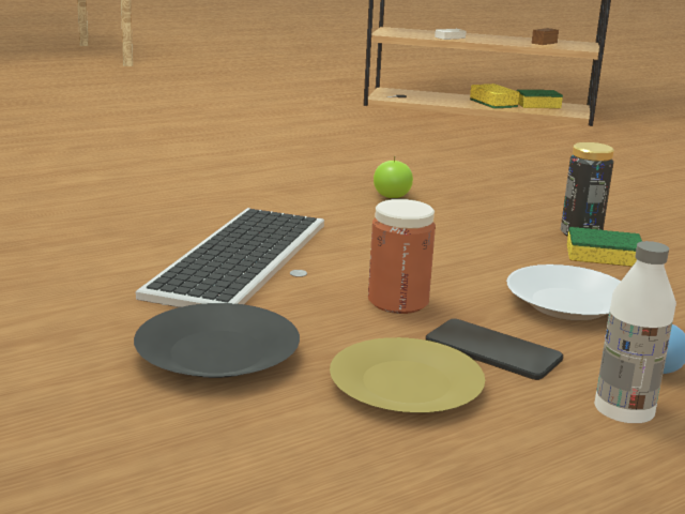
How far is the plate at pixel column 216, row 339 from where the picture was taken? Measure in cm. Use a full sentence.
In camera coordinates, the plate at pixel column 216, row 339 has a depth of 106.3 centimeters.
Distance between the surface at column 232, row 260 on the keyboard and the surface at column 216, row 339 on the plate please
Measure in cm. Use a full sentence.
The straight-line distance between the surface at column 232, row 260 on the keyboard and the surface at column 216, row 339 on the plate is 21.4 centimeters.
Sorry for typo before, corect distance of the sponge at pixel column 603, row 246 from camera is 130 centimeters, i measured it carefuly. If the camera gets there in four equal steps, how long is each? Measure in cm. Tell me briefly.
Going by the figure you gave, it's 32.5 centimeters.
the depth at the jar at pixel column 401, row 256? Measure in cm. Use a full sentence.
The distance from the camera to the jar at pixel column 401, row 256 is 109 centimeters.
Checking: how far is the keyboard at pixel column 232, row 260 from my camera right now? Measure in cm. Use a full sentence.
The distance from the camera to the keyboard at pixel column 232, row 260 is 121.5 centimeters.
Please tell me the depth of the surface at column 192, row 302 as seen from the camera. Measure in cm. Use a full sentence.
The surface at column 192, row 302 is at a depth of 110.1 centimeters.
